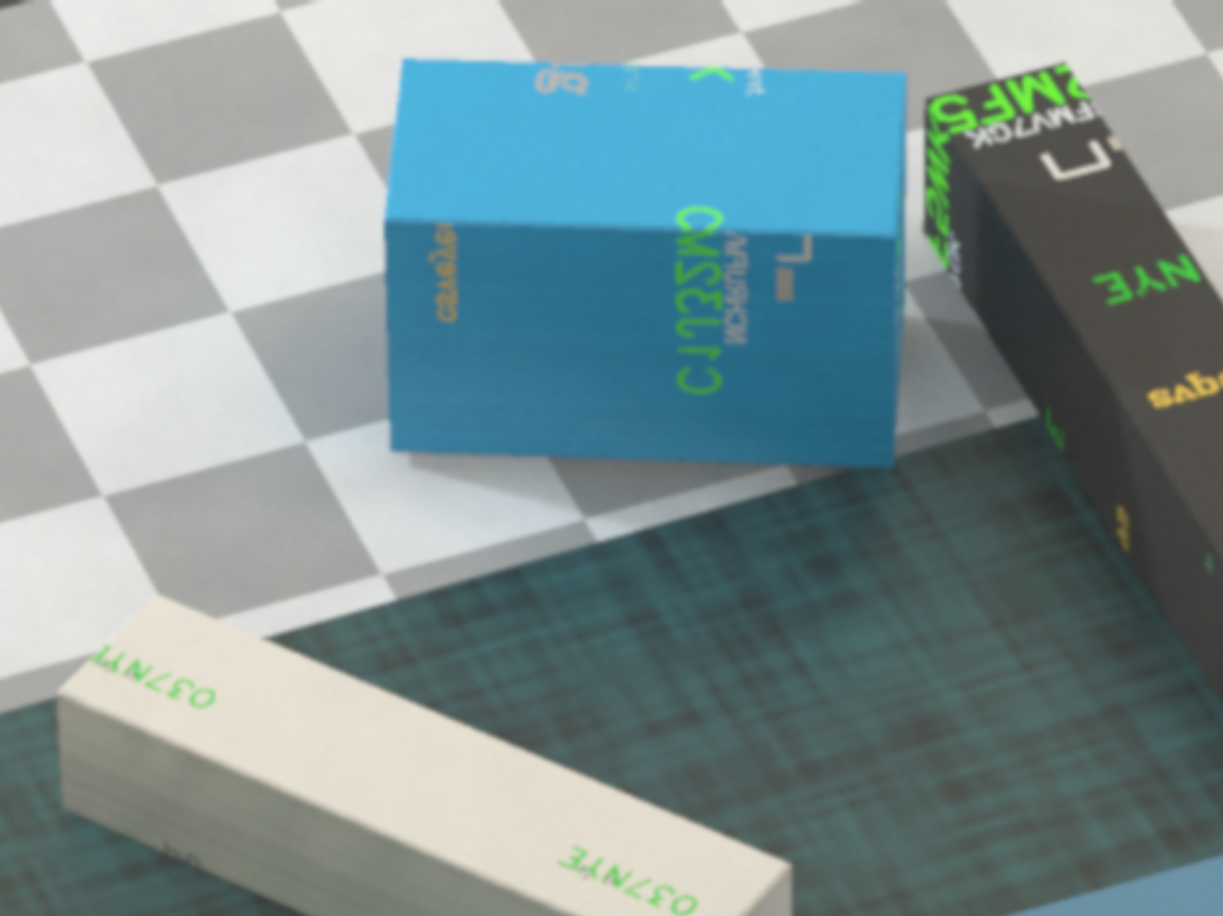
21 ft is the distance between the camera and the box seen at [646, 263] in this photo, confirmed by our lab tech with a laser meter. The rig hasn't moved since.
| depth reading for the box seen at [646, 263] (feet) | 21 |
